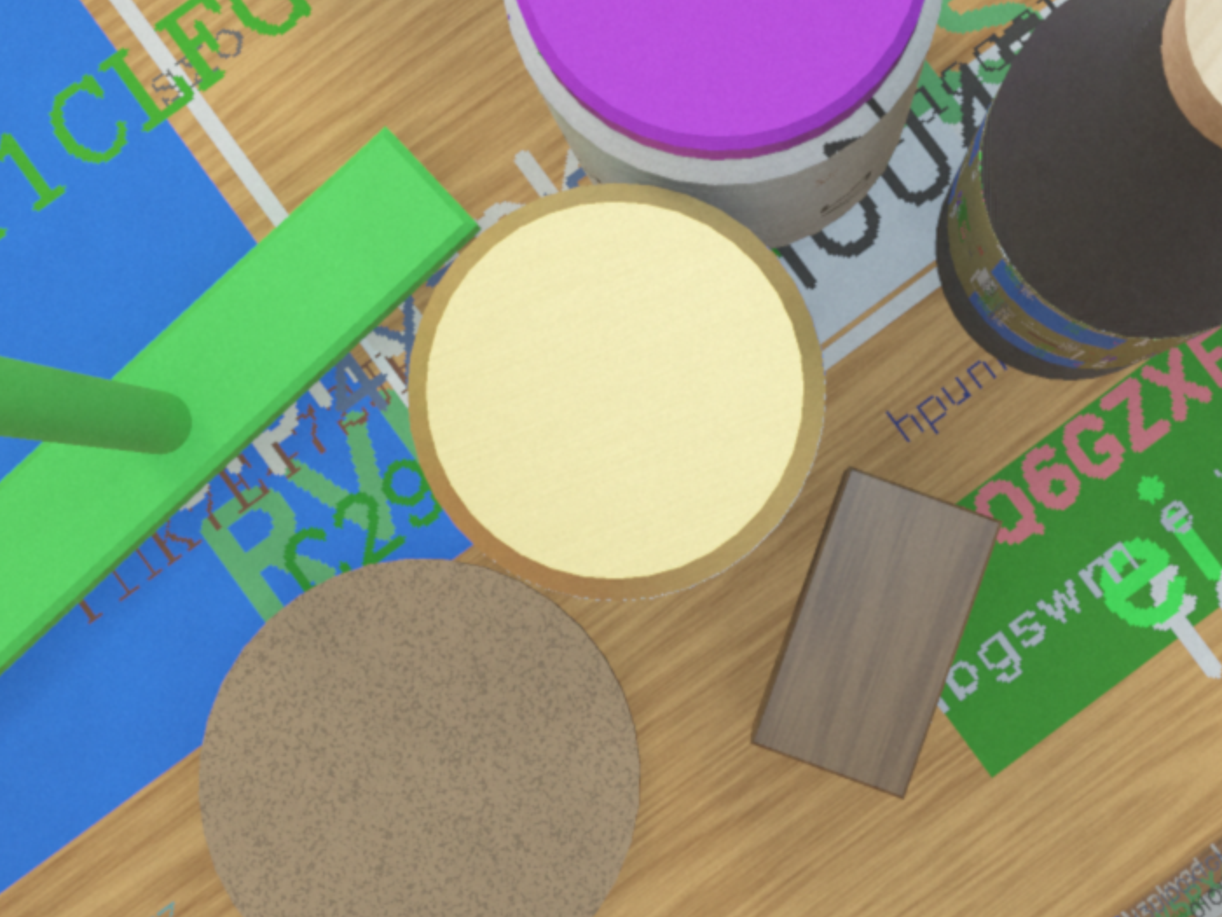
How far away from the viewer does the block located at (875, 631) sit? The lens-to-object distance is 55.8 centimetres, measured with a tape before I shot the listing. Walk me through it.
Distance ≈ 55.8 cm (from the question)
No estimate is needed, so the answer is 55.8 cm.
